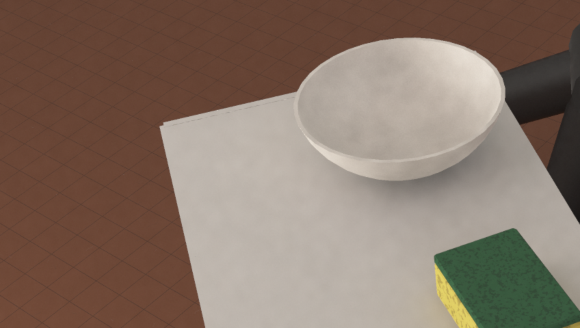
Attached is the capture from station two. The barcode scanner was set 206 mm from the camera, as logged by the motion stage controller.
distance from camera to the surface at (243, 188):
996 mm
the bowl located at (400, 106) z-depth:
1039 mm
